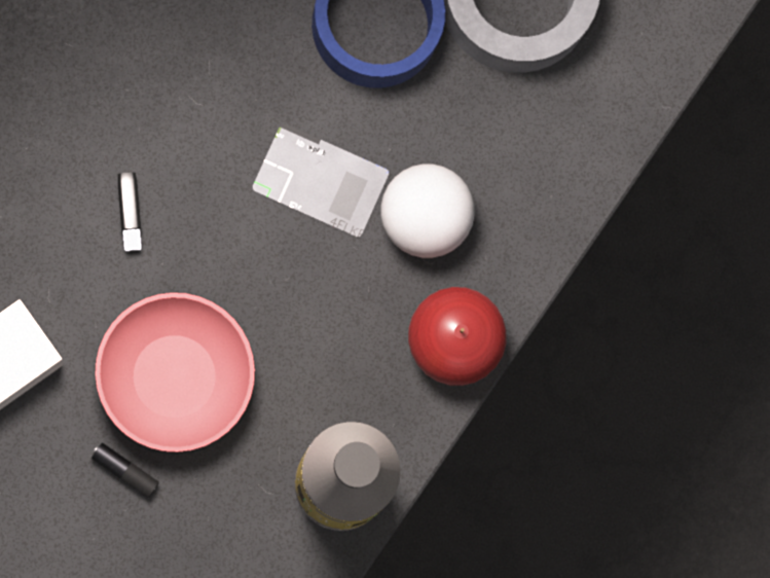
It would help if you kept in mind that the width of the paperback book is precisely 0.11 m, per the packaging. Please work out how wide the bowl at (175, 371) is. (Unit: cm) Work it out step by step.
Distance ≈ 262.0 cm
Edge pixels: (96, 372), (253, 372)
Size in the image = 253 - 96 = 157 px
Focal length ≈ 3690 px
True size = distance * size in the image / focal length = 262.0 * 157 / 3690 = 11.1 cm
